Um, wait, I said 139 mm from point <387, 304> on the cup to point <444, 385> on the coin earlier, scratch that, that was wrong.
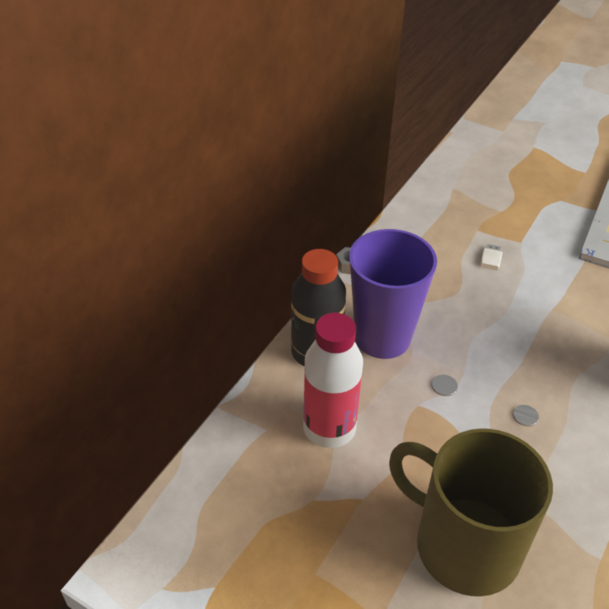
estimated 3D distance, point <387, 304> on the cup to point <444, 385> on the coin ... 100 mm
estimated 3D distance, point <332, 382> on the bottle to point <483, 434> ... 118 mm
